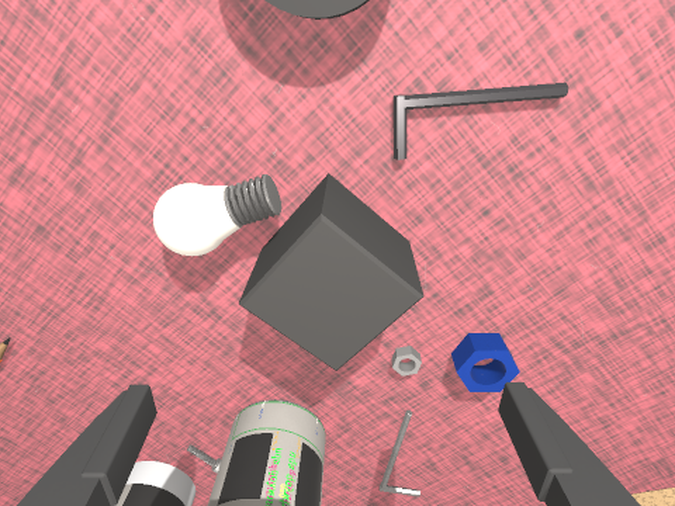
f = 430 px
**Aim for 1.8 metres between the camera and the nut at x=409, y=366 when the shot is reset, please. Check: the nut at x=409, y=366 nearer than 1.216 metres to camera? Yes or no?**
yes

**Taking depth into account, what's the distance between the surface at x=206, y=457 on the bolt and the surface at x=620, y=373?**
0.233 metres

